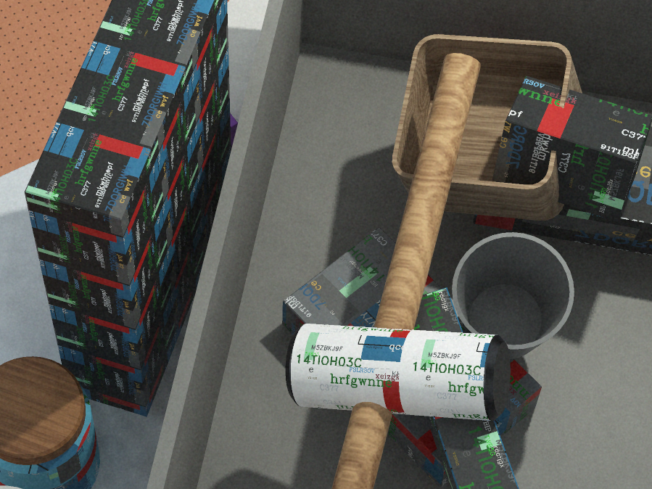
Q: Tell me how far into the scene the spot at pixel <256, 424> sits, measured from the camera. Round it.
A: 131 cm
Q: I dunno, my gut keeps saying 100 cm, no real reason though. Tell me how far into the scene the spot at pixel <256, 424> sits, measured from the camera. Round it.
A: 131 cm
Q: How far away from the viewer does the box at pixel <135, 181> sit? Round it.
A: 108 cm
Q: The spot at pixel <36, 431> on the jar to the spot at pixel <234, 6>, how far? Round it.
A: 43 cm
